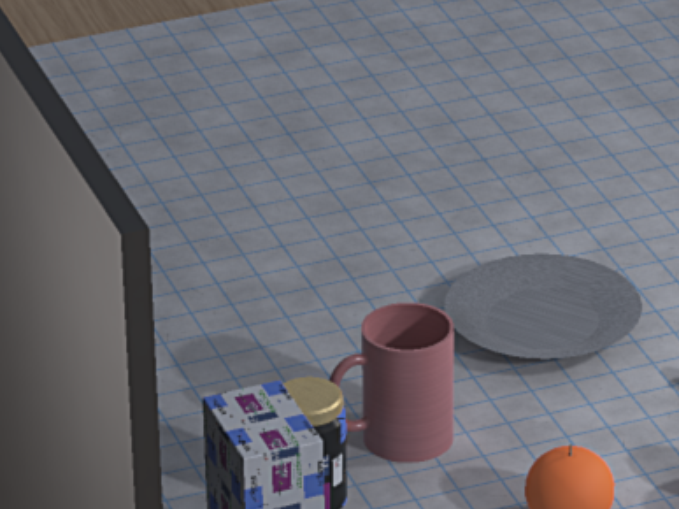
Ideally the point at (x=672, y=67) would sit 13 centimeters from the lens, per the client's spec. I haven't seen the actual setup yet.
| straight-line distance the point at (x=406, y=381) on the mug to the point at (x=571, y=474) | 18 centimeters |
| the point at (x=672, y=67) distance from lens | 408 centimeters |
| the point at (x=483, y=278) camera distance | 371 centimeters |
